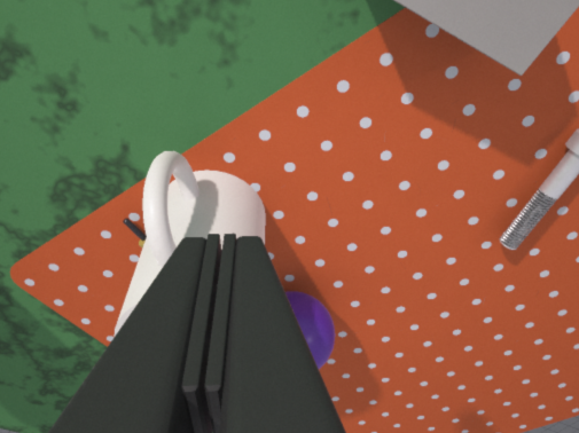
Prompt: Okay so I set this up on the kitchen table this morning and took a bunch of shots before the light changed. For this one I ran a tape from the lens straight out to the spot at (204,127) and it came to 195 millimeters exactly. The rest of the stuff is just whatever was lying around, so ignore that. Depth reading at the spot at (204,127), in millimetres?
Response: 195 millimeters

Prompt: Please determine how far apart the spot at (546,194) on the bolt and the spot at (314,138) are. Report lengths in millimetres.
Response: approx. 107 millimeters

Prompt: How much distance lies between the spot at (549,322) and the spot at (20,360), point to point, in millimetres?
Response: approx. 322 millimeters

